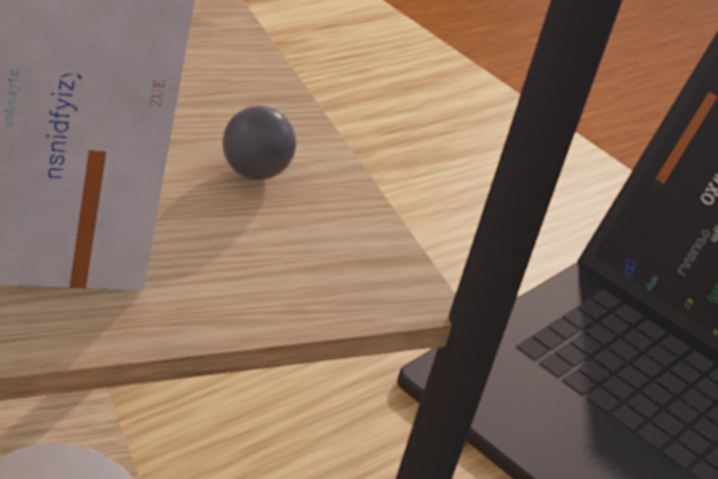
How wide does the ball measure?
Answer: 24mm
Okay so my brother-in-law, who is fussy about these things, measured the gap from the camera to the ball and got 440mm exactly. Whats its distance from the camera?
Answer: 440mm
